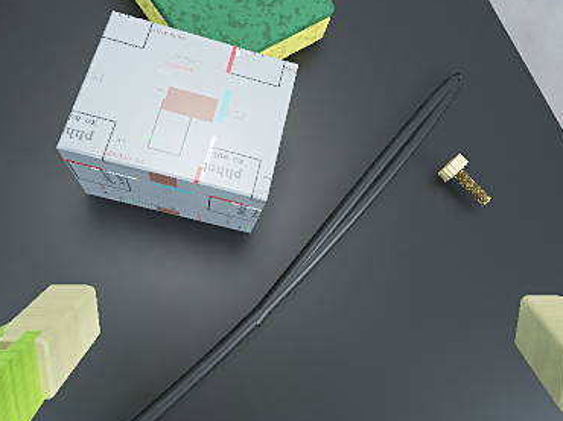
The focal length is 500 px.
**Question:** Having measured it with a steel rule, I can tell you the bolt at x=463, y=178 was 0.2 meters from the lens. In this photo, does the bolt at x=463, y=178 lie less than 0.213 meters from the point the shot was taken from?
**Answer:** yep

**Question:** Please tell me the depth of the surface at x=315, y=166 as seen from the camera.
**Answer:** 0.199 meters

